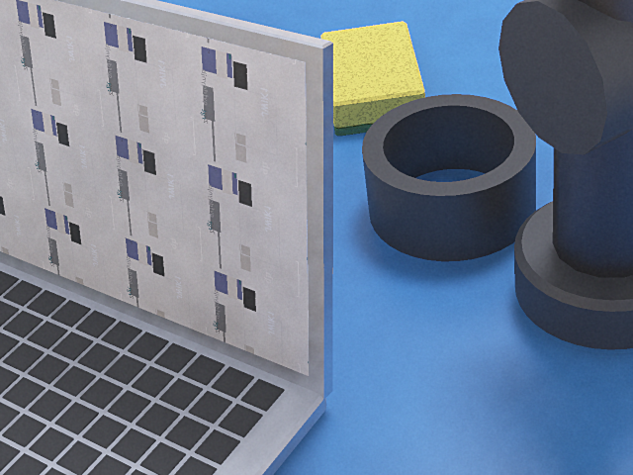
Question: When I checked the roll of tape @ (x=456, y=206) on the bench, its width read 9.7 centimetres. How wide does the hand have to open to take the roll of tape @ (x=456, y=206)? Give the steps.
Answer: Actual size = 9.7 cm (given)
Answer: 9.7 cm
